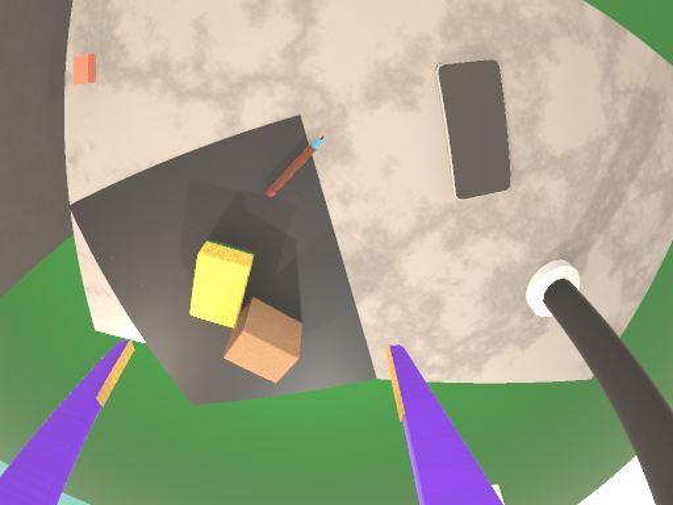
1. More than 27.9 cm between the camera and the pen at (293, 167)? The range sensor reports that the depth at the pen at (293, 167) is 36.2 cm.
yes
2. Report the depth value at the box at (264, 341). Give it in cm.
39.6 cm
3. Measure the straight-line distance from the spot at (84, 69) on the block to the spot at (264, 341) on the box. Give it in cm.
38.6 cm
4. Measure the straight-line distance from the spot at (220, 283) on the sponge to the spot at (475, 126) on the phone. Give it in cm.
33.8 cm
